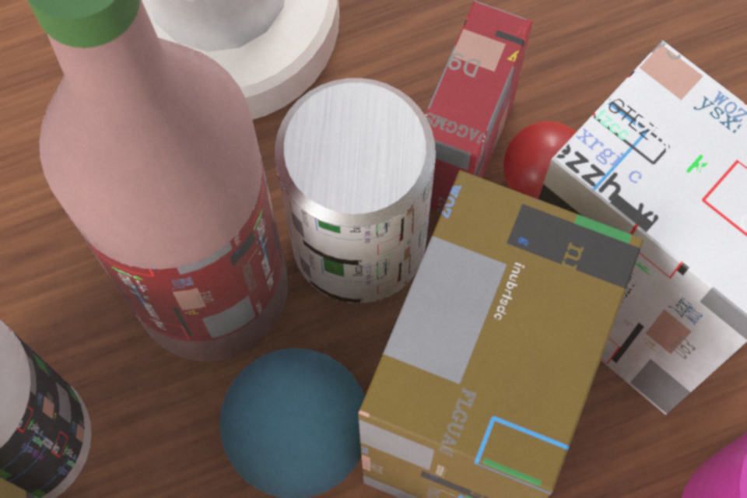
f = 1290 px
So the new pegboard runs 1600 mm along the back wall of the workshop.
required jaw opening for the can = 64 mm
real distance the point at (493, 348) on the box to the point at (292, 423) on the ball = 130 mm
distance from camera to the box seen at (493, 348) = 450 mm
